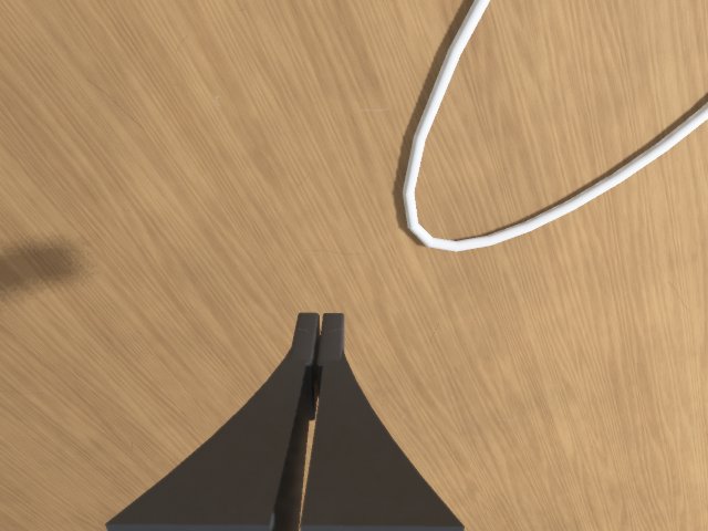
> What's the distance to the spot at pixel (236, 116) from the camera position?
about 206 mm
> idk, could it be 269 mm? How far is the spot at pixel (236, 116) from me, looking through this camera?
about 206 mm
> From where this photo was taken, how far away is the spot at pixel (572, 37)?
about 194 mm
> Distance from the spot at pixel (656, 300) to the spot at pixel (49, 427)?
about 403 mm
